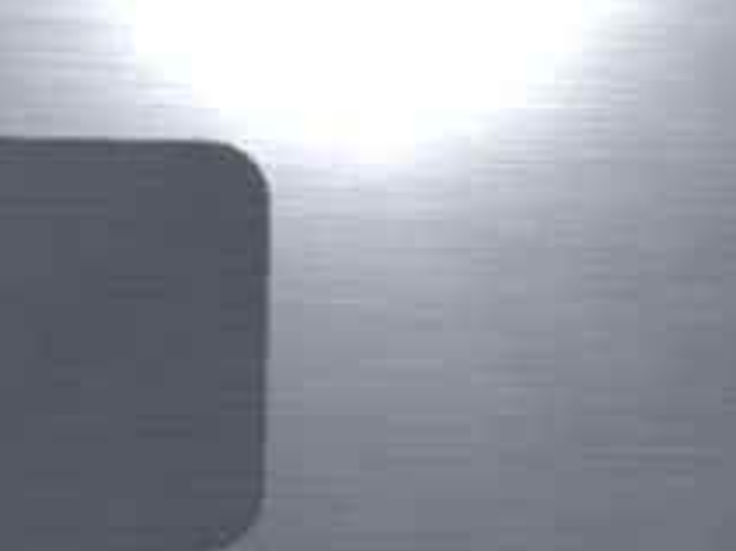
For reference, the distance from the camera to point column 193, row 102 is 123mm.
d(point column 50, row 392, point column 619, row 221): 53mm
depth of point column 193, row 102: 123mm
